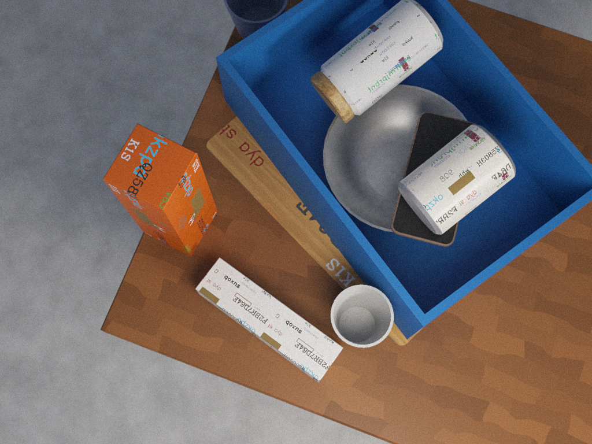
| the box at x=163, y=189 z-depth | 29.4 in |
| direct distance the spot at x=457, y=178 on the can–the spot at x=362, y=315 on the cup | 8.3 in |
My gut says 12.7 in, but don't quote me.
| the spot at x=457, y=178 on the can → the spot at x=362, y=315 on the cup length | 8.3 in |
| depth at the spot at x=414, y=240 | 37.2 in |
